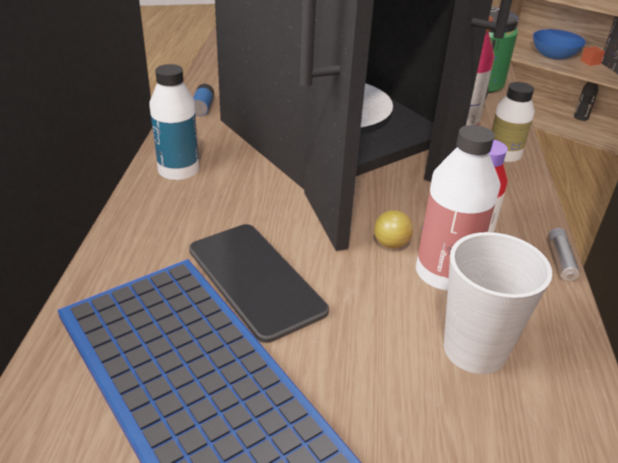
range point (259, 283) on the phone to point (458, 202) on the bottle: 19.9 cm
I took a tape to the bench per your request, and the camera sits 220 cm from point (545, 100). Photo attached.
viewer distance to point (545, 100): 220 cm
